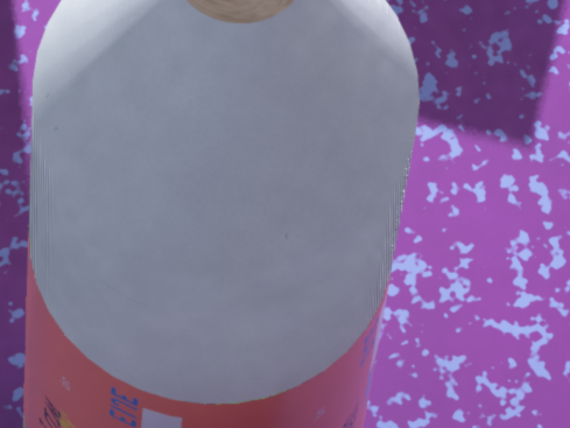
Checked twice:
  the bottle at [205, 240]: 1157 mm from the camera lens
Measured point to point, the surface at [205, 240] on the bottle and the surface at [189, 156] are 23 mm apart.
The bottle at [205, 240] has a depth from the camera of 1157 mm.
